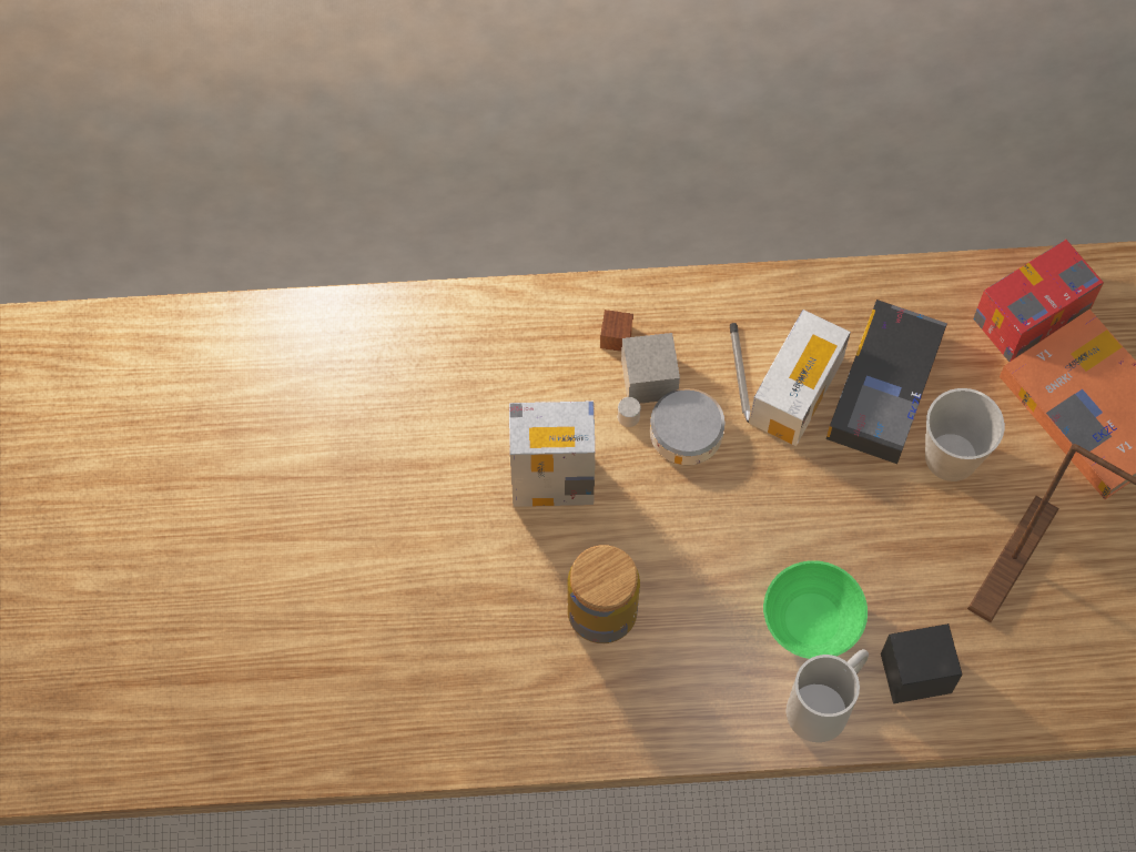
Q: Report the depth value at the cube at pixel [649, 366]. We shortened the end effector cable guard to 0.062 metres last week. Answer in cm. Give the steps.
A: Actual size ≈ 6.1 cm
Edge pixels: (624, 372), (676, 364)
Apparent size = √((676 − 624)² + (372 − 364)²) = 53 px
Focal length ≈ 2140 px
Depth = focal length × actual size ÷ apparent size = 2140 × 6.1 ÷ 53 = 246.3 cm
